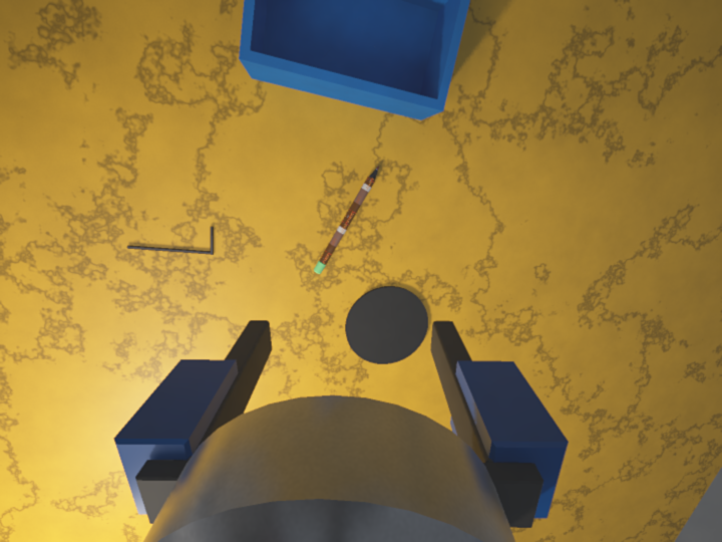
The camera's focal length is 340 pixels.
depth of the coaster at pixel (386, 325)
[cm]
~40.7 centimeters
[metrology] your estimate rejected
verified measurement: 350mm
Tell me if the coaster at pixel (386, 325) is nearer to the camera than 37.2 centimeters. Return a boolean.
True
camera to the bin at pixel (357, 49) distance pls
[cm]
~27.5 centimeters
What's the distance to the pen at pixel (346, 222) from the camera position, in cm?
~30.9 centimeters
